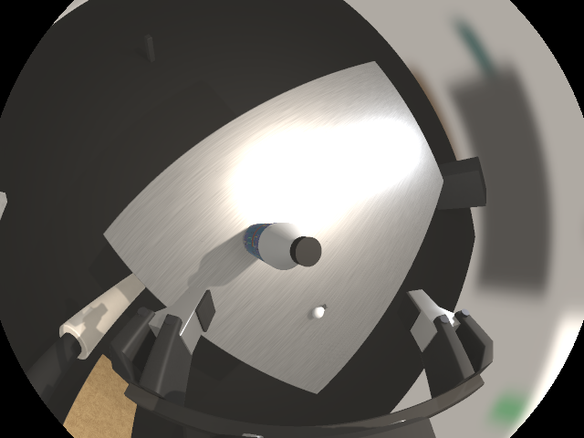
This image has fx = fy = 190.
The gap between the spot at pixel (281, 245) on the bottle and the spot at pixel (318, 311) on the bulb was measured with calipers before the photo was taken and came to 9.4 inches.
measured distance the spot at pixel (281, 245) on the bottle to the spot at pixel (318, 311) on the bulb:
9.4 inches
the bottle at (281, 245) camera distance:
7.4 inches
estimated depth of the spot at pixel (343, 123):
16.9 inches
